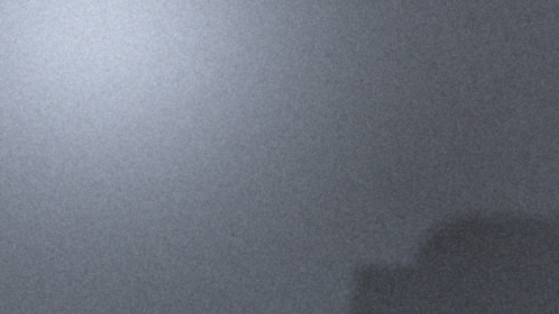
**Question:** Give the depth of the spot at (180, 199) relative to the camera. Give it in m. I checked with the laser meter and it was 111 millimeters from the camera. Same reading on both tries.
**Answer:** 0.111 meters.

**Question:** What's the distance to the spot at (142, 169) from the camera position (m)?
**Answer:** 0.11 meters.

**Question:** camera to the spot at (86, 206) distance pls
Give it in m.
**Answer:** 0.115 meters.

